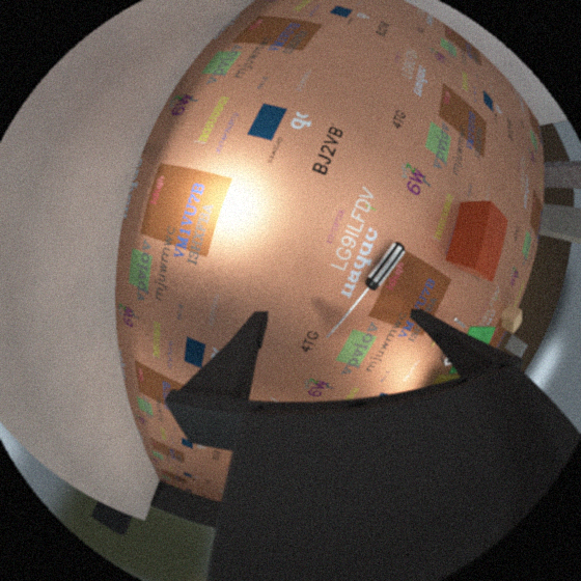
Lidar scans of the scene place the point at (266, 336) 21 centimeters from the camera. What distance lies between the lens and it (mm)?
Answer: 210
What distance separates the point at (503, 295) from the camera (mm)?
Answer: 198
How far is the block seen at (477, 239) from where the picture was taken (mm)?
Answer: 136
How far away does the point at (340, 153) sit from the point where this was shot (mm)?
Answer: 154
